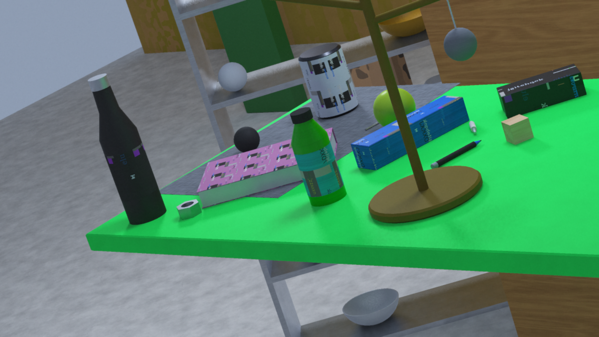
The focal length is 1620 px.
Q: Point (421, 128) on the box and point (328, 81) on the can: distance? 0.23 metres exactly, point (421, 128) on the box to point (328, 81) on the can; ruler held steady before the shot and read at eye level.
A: I get 0.23 metres.
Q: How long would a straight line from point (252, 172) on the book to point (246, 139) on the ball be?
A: Straight line: 0.14 metres.
